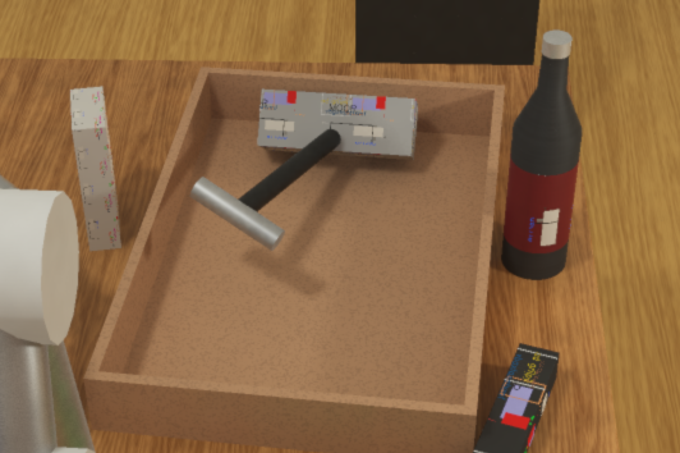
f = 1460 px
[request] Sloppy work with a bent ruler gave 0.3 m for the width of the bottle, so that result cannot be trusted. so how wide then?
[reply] About 0.07 m
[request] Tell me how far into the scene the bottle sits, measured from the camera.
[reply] About 1.6 m
